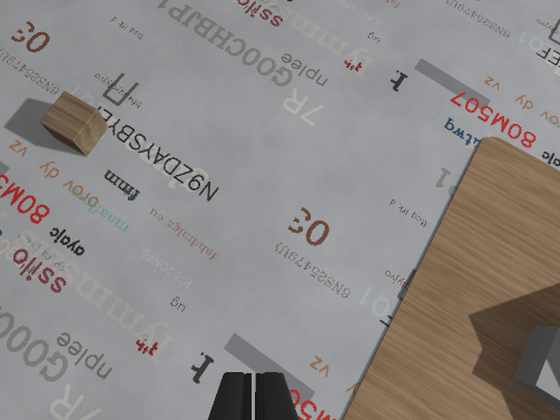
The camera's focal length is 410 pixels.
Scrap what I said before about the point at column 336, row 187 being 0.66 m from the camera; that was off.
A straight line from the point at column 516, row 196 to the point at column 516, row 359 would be 0.092 m long.
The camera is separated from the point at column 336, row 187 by 0.243 m.
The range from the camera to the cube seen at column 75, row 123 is 0.212 m.
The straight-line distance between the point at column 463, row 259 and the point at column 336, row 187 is 0.081 m.
